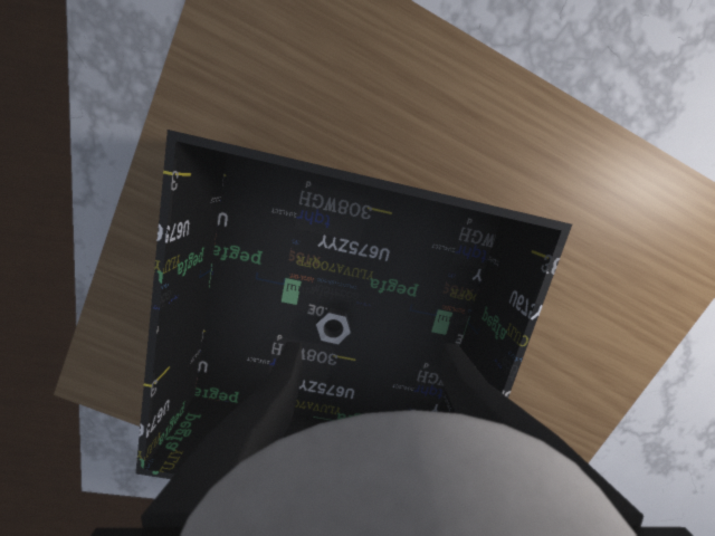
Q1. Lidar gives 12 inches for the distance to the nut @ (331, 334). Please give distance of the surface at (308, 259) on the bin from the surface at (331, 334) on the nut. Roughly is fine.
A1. It comes to 3 inches.

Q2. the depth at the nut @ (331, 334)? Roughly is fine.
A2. That's given as 12 inches.

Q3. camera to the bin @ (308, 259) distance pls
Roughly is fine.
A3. The camera is 12 inches from the bin @ (308, 259).

